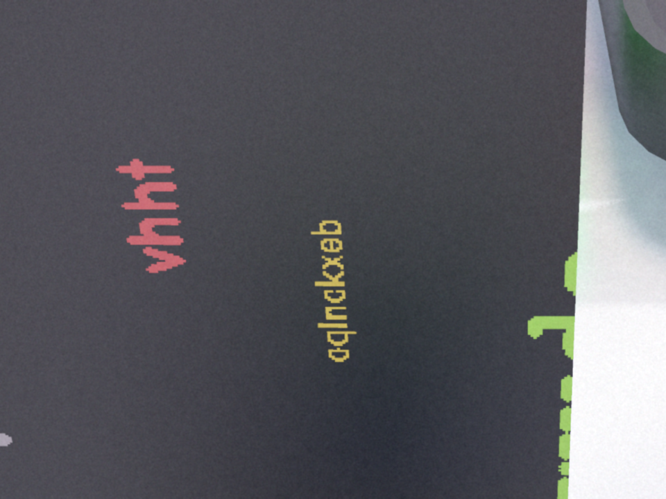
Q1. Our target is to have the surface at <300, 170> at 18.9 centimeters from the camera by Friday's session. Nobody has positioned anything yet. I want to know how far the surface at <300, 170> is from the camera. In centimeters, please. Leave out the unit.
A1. 21.5

